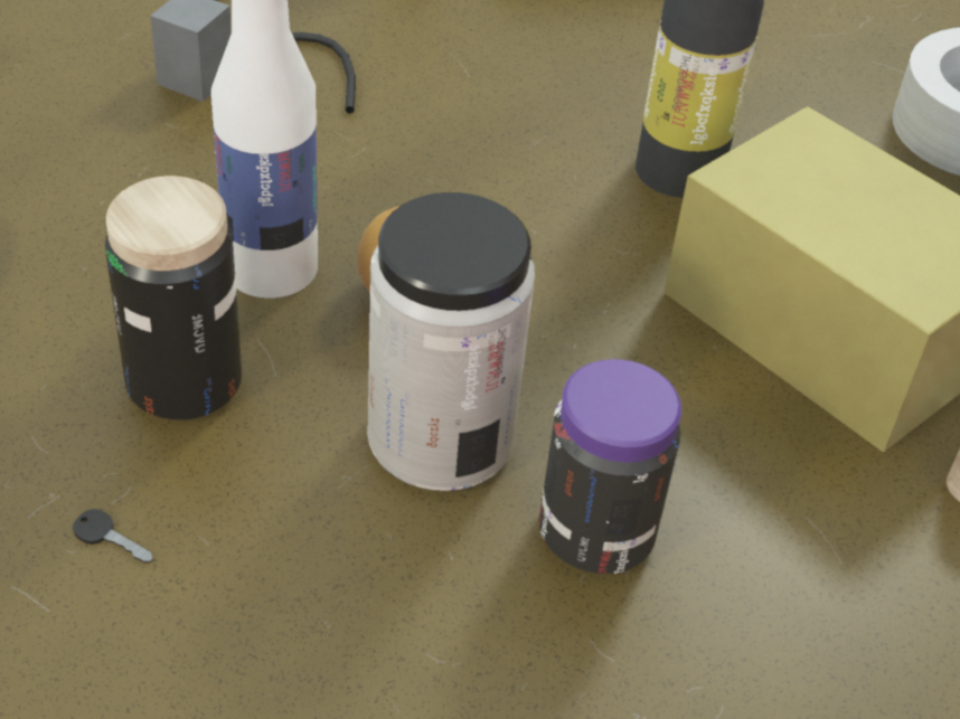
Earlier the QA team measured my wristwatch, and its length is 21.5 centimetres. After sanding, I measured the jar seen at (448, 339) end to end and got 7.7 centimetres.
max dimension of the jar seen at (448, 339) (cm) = 7.7
